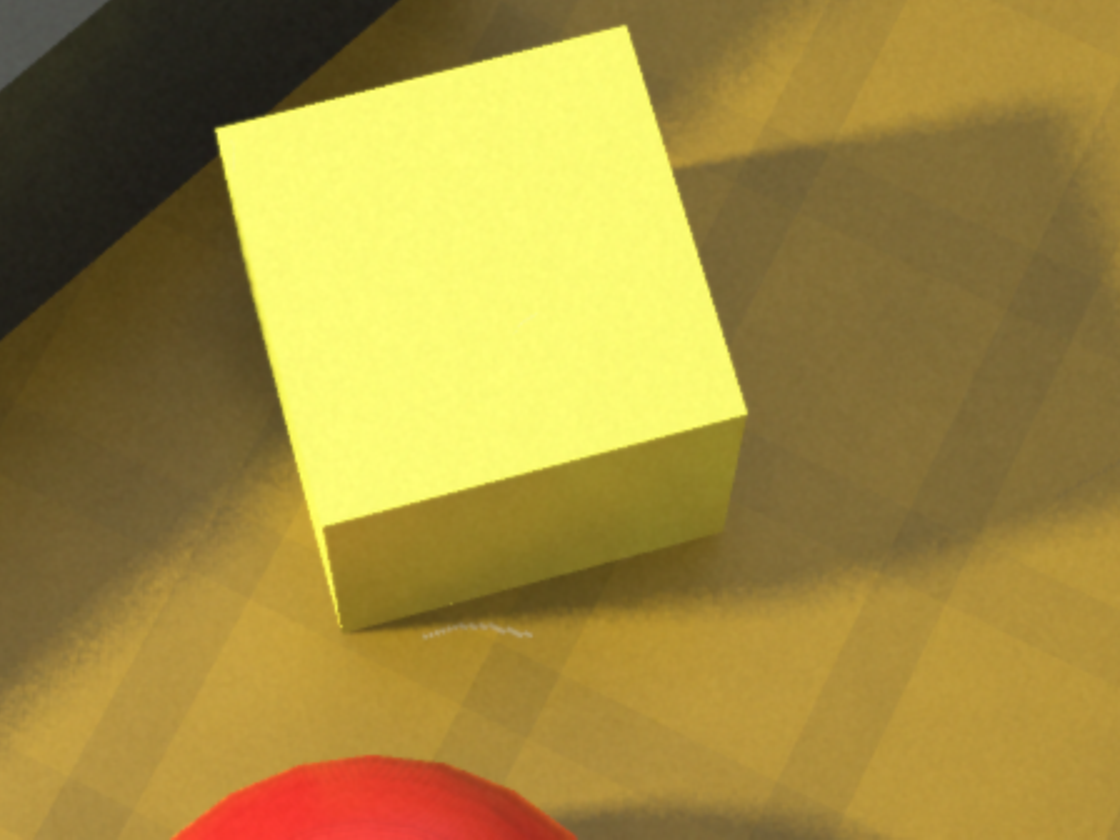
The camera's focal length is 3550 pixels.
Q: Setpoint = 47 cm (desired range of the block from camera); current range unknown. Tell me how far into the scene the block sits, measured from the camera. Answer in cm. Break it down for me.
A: Actual span ≈ 5.8 cm
Edge pixels: (275, 382), (700, 269)
Span in the image = √((700 - 275)² + (382 - 269)²) = 440 px
Depth = focal length · actual span / span in the image = 3550 · 5.8 / 440 = 46.8 cm
